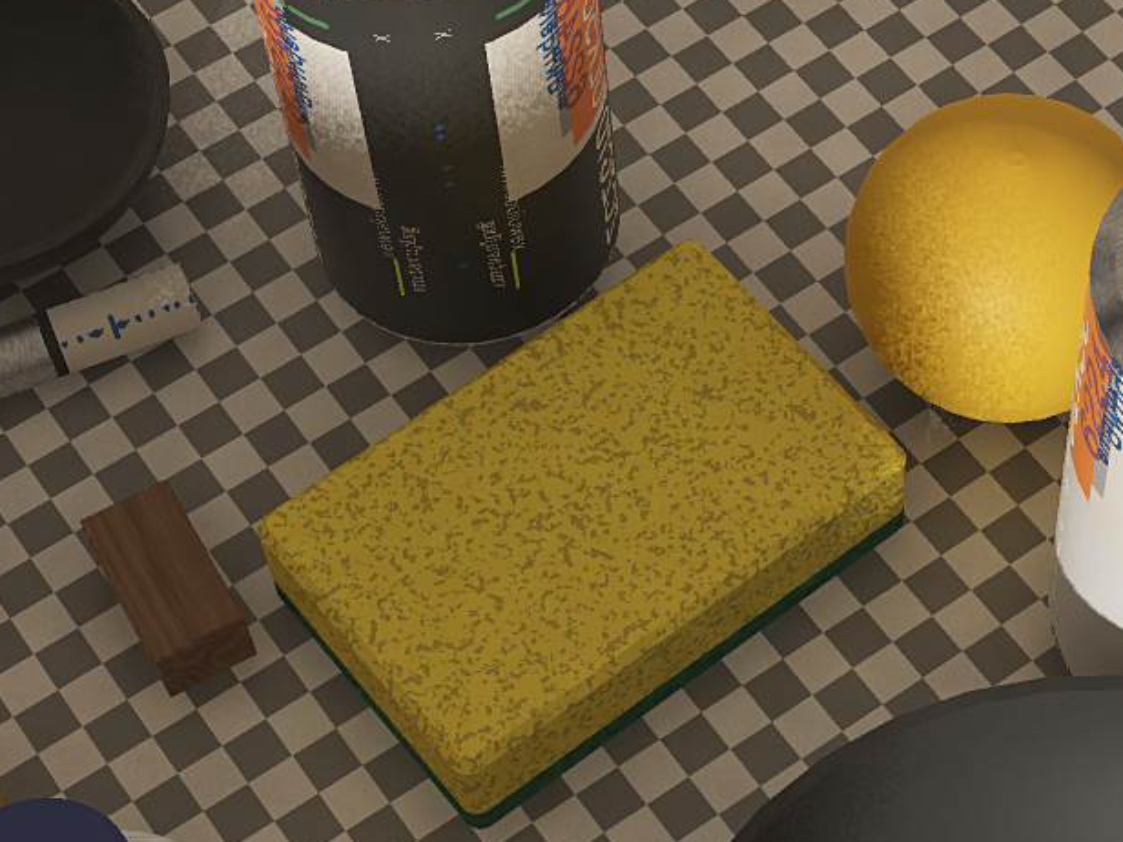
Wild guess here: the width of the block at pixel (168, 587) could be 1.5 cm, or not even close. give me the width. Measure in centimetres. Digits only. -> 1.9
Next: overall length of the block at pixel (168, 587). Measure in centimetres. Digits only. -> 4
